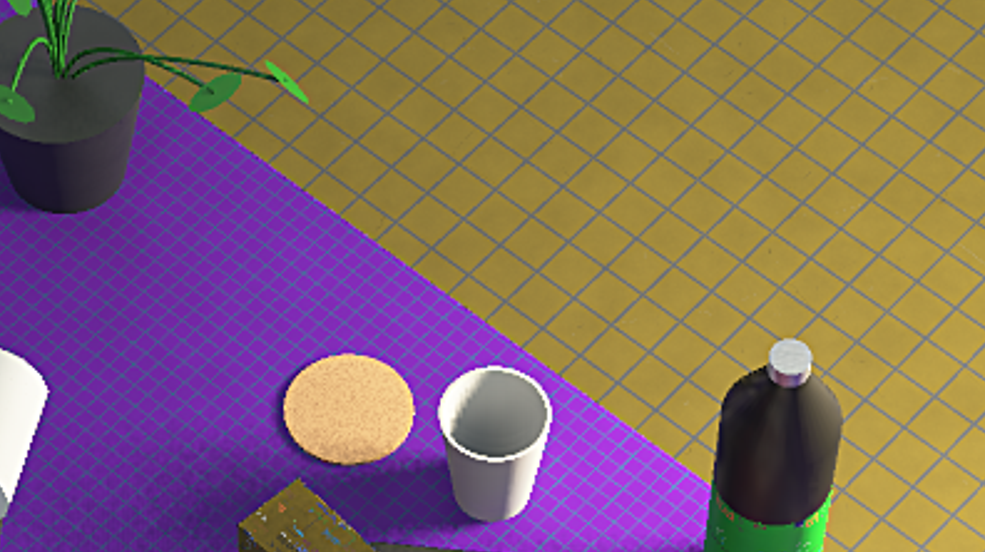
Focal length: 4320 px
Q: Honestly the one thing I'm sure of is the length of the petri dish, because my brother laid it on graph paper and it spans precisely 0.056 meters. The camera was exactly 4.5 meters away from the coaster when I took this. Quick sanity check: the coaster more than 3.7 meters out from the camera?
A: Yep
